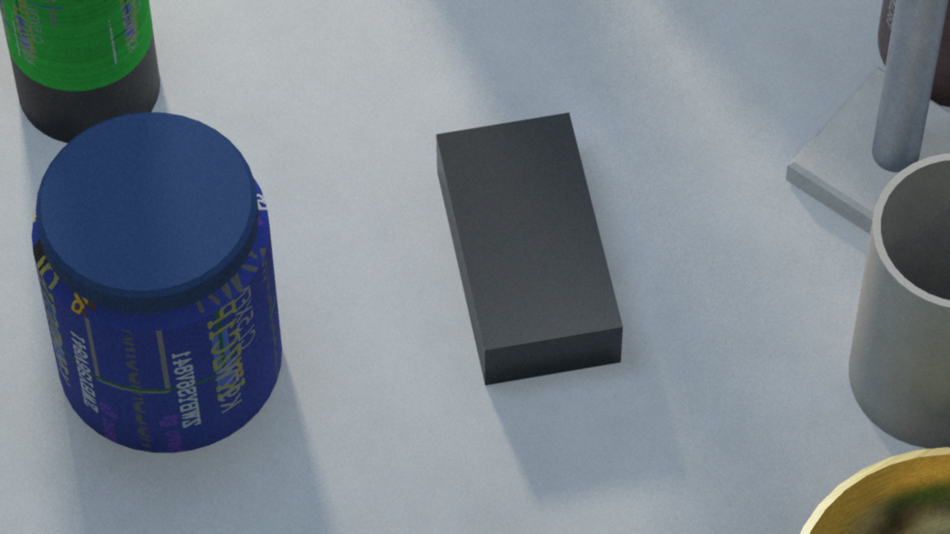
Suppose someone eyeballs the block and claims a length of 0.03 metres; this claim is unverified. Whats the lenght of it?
The span of the block along its longest direction is 0.11 metres.
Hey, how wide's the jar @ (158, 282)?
Edge to edge, the jar @ (158, 282) spans 0.09 metres.
